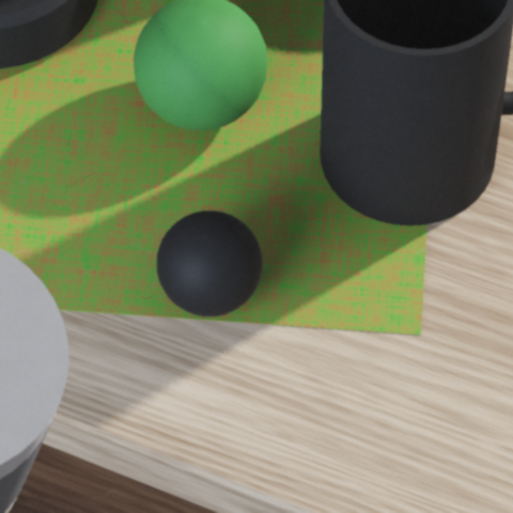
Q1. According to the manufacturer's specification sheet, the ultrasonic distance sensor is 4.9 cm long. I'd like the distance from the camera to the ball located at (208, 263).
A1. 91.5 cm

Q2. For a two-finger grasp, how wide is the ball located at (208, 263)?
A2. 4.2 cm

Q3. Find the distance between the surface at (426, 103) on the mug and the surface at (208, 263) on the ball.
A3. 10.6 cm

